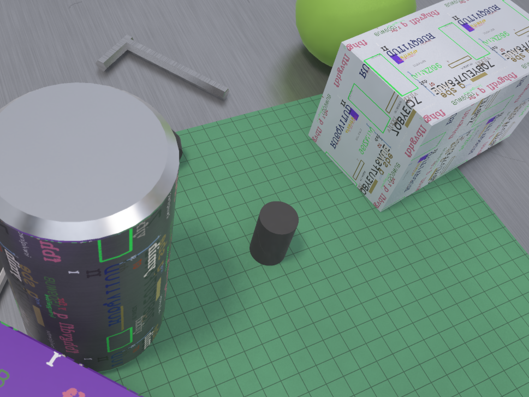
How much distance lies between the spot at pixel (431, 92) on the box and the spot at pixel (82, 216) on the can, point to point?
19.8cm
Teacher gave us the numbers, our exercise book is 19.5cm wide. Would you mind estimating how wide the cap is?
1.9cm
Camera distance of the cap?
29.2cm
